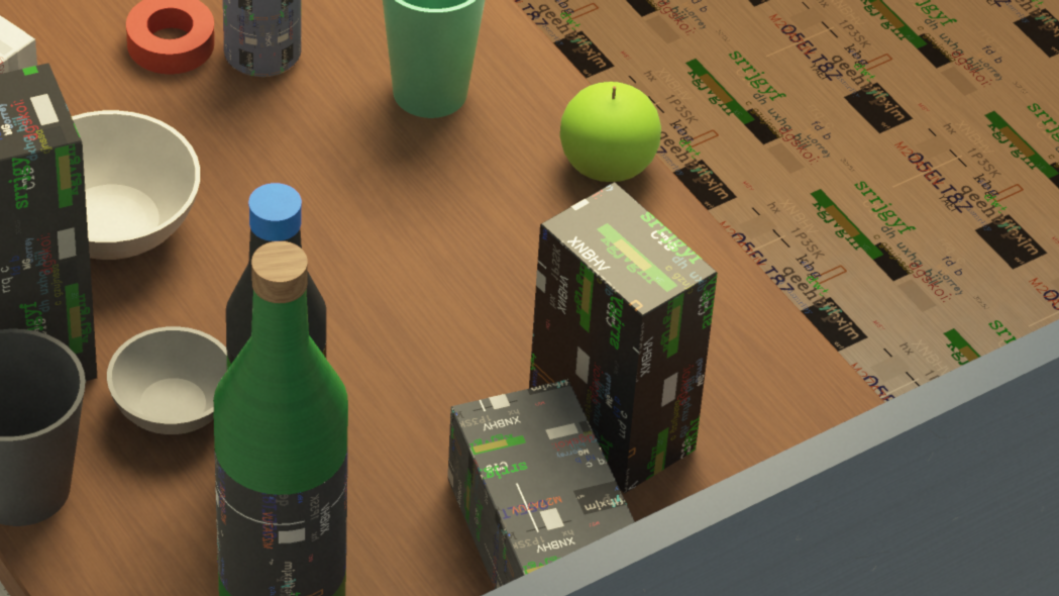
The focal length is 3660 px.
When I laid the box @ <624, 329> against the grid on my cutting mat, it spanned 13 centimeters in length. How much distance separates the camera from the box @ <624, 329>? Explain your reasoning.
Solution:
Physical span = 13.0 cm (your figure)
Edges: (613, 475), (632, 198)
Apparent span = √((632 − 613)² + (475 − 198)²) = 278 px
Depth = focal length × physical span ÷ apparent span = 3660 × 13.0 ÷ 278 = 171.2 cm
